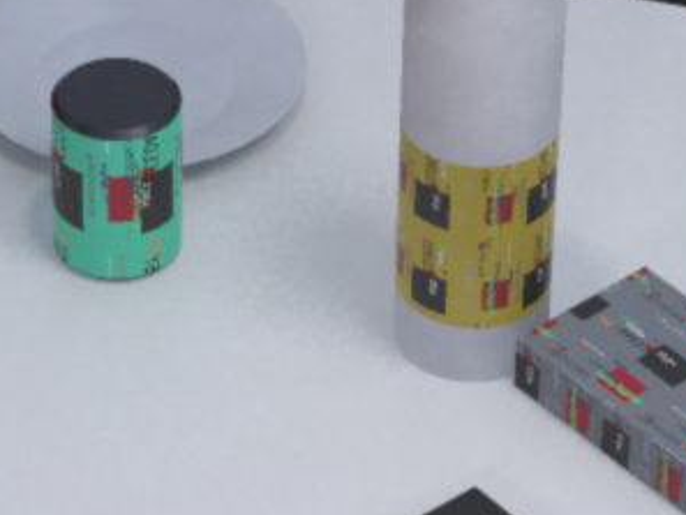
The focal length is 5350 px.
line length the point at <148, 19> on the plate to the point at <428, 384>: 0.37m.
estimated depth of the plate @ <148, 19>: 3.24m.
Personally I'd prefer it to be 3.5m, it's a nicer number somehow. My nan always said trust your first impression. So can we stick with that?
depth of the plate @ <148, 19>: 3.24m.
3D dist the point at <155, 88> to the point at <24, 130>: 0.15m.
